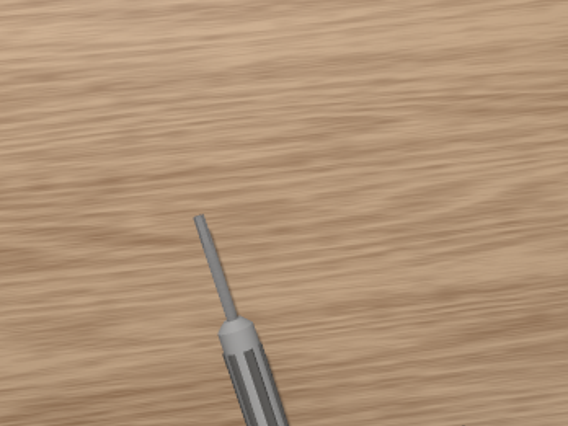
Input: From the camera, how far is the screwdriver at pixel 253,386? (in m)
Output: 0.225
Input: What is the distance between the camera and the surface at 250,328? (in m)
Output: 0.227
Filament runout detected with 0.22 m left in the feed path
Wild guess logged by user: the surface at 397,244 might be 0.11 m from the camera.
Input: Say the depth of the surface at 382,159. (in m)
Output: 0.235
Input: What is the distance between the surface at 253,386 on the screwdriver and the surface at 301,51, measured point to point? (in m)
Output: 0.107
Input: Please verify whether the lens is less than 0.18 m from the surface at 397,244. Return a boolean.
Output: false
